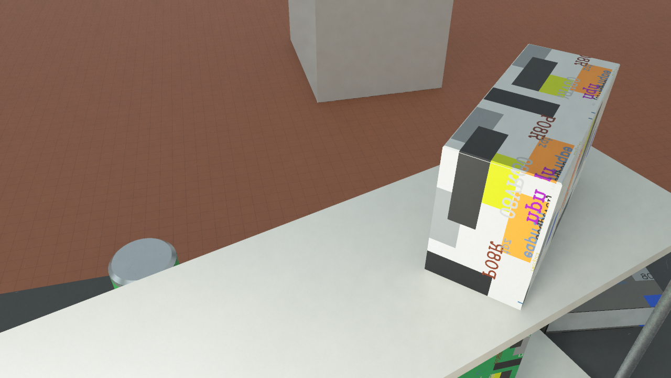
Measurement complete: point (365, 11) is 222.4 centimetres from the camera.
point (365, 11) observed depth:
222.4 centimetres.
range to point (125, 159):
209.9 centimetres.
